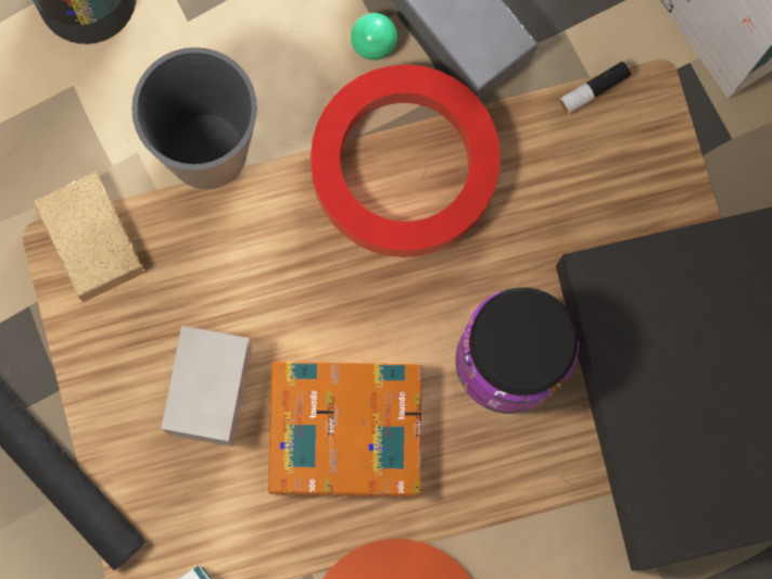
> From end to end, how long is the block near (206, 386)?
Around 61 mm, longest side.
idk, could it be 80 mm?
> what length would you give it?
around 61 mm
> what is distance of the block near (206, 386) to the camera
I'd say 1074 mm.
